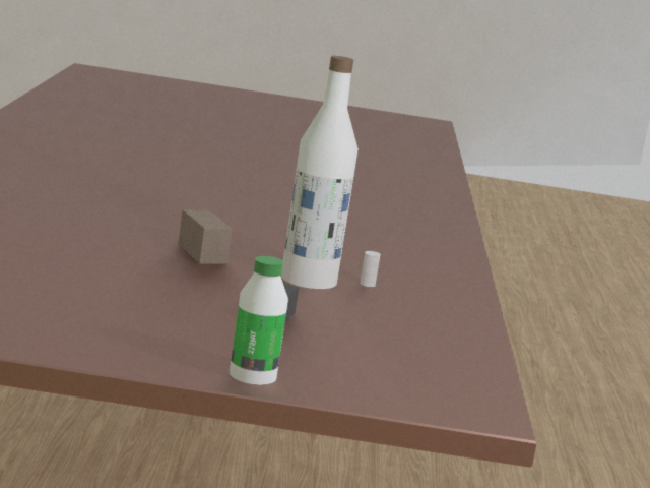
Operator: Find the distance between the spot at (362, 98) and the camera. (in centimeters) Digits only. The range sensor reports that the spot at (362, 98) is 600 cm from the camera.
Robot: 600
